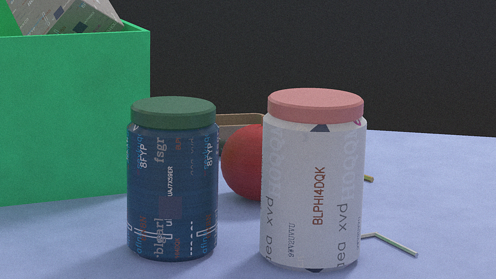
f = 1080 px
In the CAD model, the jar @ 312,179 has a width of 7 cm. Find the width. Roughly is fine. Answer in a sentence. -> The jar @ 312,179 has a width of 7 cm.
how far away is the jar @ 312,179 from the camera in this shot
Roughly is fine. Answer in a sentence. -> The distance between the lens and the jar @ 312,179 is 72 cm.
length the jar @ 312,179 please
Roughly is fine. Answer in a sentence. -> Along its longest axis, the jar @ 312,179 measures 13 cm.
